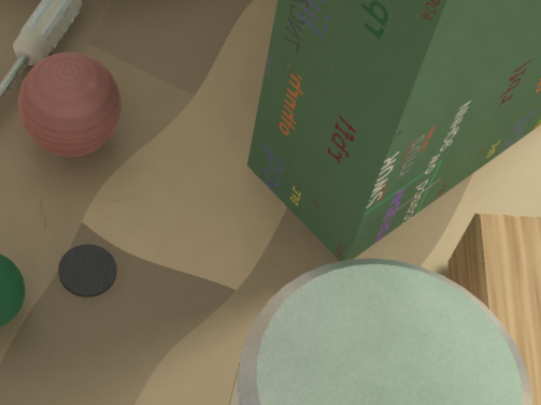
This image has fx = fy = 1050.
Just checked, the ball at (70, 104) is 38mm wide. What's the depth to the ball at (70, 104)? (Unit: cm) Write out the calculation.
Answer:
Physical size = 3.8 cm (given)
Endpoints: (18, 104), (120, 104)
Apparent size = 120 - 18 = 102 px
Distance from the camera = focal length * physical size / apparent size = 1050 * 3.8 / 102 = 39.1 cm
